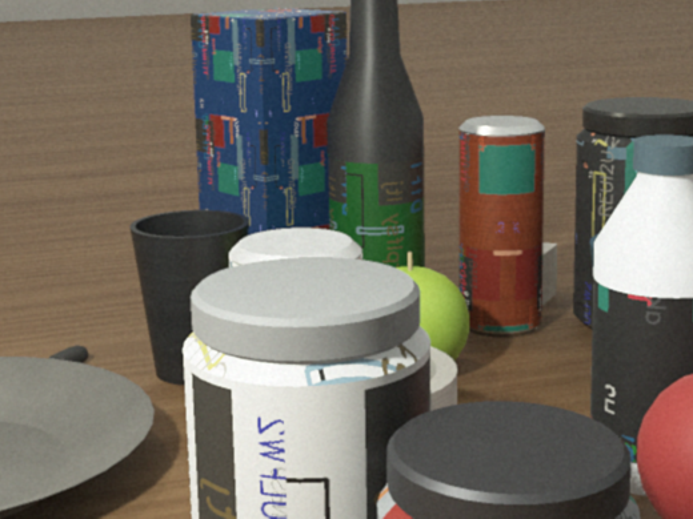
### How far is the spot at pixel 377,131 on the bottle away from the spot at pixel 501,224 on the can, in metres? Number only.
0.097

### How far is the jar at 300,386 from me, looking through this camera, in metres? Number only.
0.387

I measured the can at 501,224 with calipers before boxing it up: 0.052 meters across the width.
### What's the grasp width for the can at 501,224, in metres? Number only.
0.052

